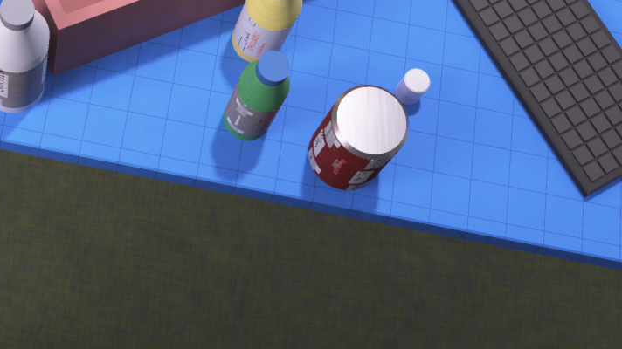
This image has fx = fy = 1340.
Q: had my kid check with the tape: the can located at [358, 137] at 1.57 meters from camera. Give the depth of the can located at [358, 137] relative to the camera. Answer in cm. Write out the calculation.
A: Depth ≈ 157.0 cm (from the question)
Answer: 157.0 cm
